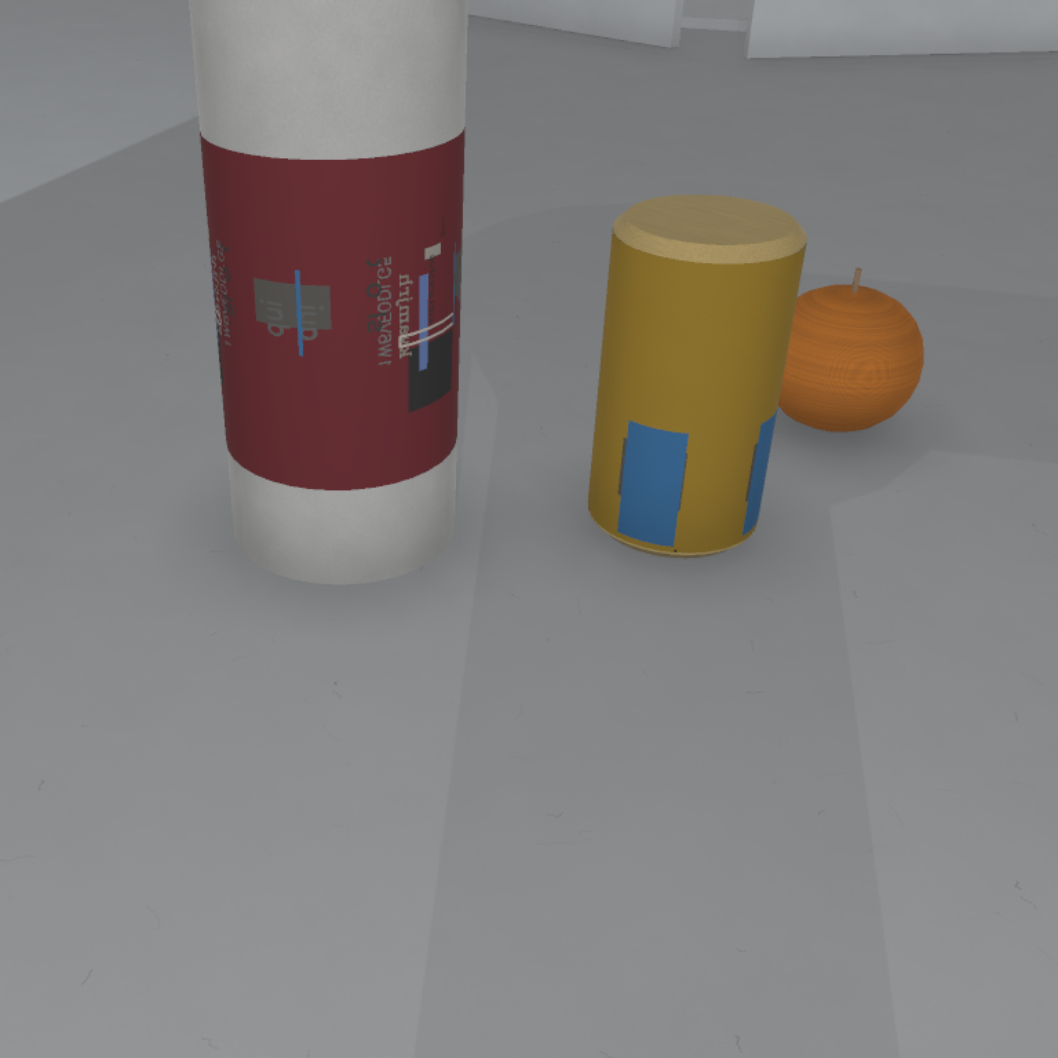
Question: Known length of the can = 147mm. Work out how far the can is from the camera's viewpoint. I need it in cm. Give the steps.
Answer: Real size ~ 14.7 cm (as stated)
Endpoints: (656, 554), (716, 196)
Apparent size = sqrt((716 - 656)**2 + (554 - 196)**2) = 363 px
Focal length ~ 1220 px
Depth = focal length * real size / apparent size = 1220 * 14.7 / 363 = 49.4 cm
